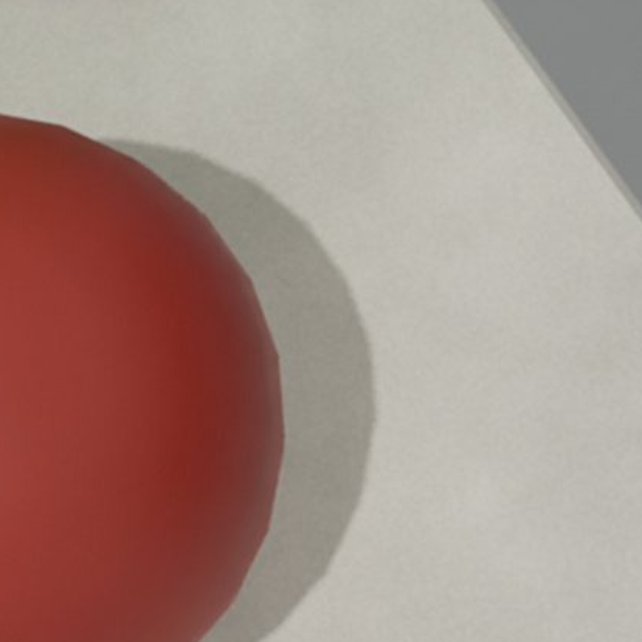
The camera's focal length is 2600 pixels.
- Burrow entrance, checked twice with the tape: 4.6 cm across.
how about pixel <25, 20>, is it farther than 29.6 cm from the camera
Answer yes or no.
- yes
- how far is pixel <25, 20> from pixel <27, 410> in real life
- roughly 10.7 cm
